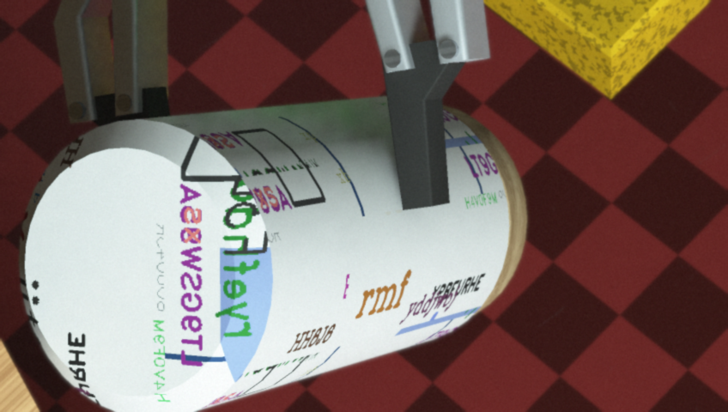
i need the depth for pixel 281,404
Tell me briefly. 1563 mm from the camera.
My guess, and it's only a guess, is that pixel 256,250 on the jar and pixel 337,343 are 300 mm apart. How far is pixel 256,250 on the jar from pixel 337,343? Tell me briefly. Looks like 54 mm.
